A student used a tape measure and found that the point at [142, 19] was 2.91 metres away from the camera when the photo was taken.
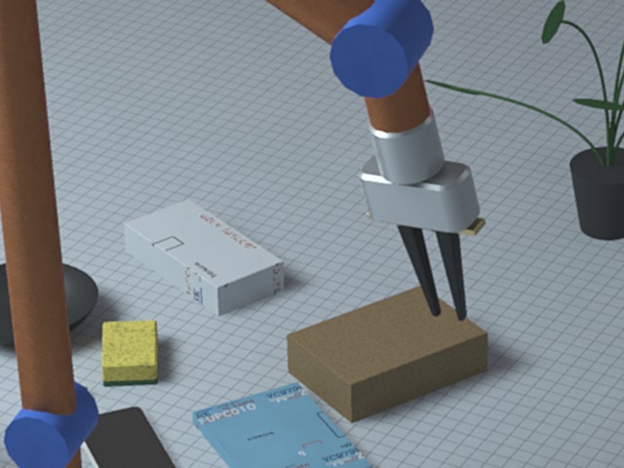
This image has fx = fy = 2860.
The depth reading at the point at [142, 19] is 2.91 metres.
